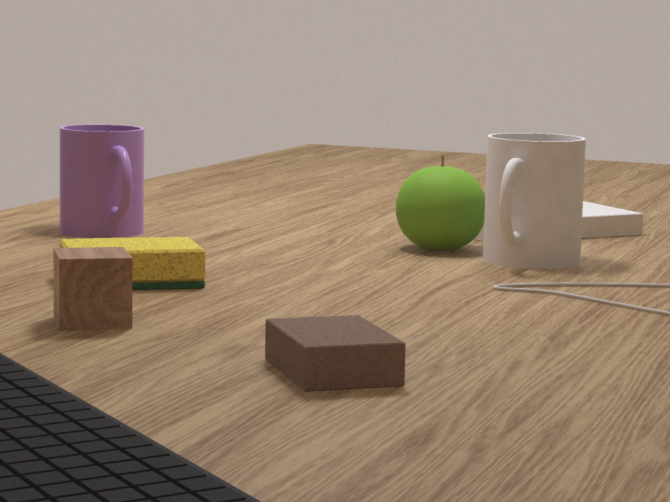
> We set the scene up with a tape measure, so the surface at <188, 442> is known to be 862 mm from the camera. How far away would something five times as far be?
4310 mm
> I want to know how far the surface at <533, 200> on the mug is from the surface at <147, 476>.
737 mm
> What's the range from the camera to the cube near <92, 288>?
1130 mm
